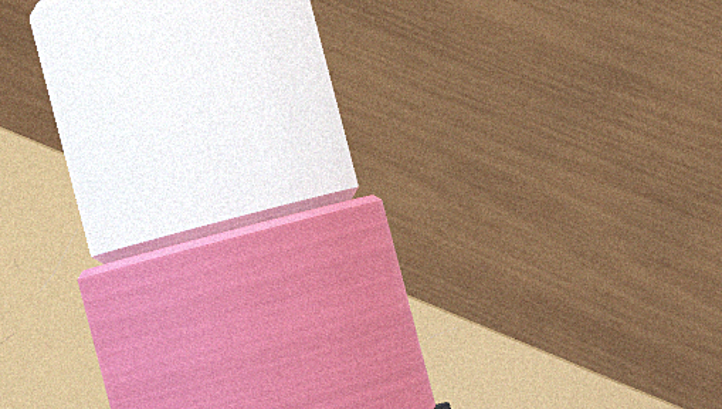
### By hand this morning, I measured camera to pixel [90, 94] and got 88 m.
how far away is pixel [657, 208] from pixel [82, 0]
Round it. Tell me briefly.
Approximately 119 cm.

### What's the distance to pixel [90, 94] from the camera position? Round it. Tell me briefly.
About 88 cm, going by the photo. Is 88 m a typo?

